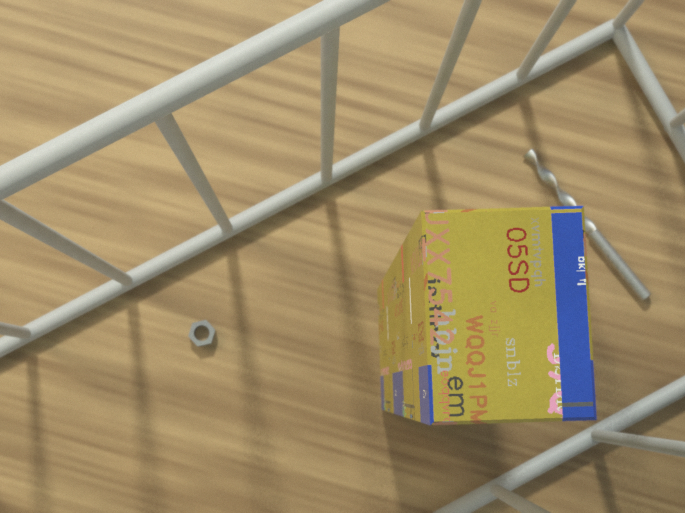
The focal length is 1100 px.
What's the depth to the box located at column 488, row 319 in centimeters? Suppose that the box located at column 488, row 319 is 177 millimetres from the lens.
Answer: 17.7
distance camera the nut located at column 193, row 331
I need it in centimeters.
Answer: 31.4
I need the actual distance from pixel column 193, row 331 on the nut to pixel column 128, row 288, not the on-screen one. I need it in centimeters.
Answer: 2.2
